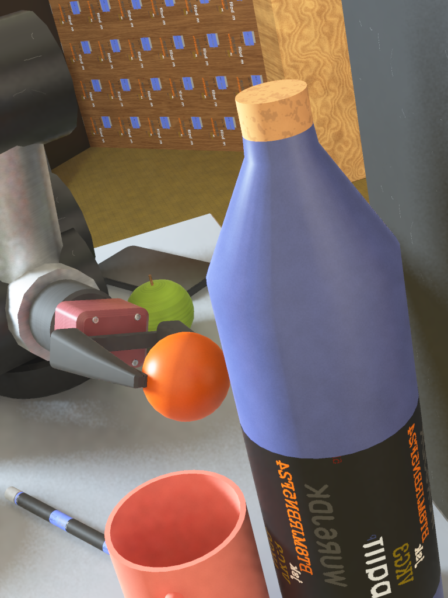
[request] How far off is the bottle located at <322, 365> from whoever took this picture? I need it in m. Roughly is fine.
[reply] 0.39
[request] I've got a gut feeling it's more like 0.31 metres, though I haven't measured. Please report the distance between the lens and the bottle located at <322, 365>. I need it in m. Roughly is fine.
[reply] 0.39
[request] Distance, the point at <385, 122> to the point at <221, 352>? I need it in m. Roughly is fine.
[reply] 0.54
